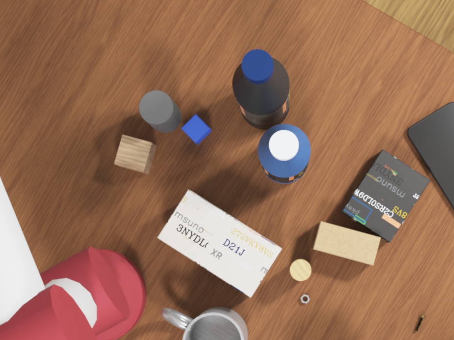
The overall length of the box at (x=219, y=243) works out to 12.3 centimetres.
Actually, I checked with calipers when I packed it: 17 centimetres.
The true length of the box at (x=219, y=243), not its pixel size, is 17 centimetres.
